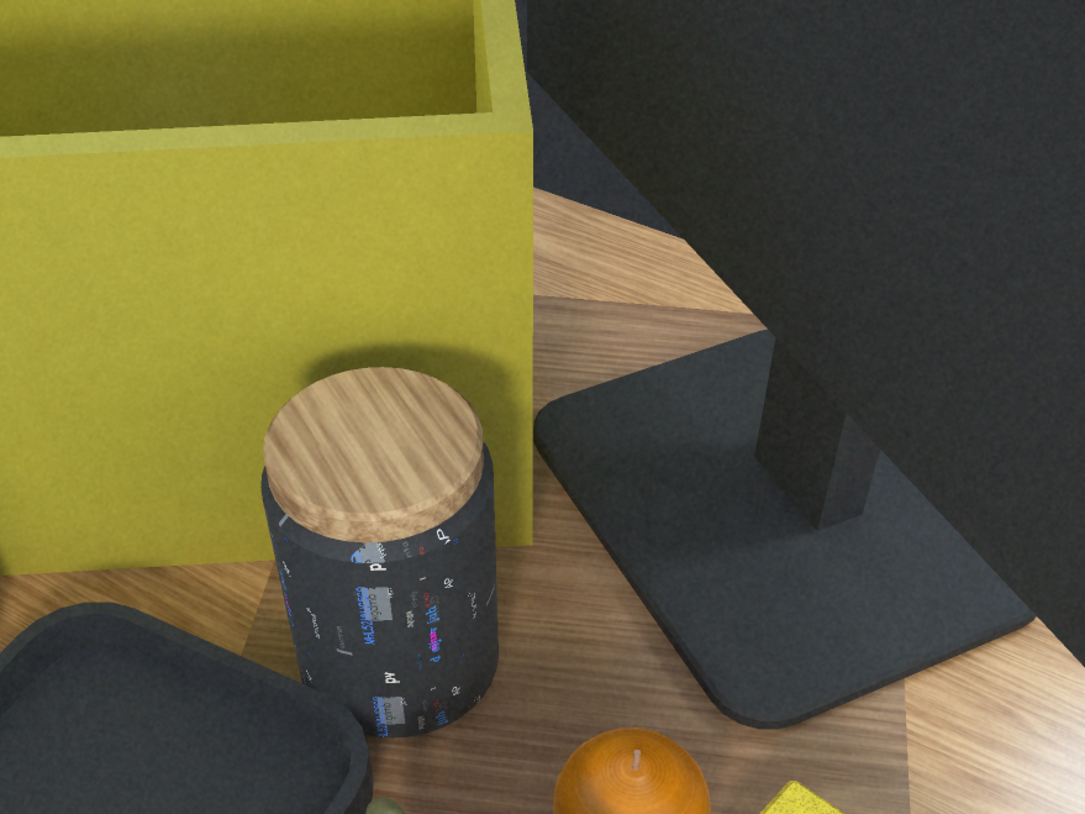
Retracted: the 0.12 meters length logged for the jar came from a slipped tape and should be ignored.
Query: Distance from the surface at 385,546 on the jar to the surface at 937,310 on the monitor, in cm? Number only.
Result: 21.2
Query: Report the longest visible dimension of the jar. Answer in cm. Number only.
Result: 15.2
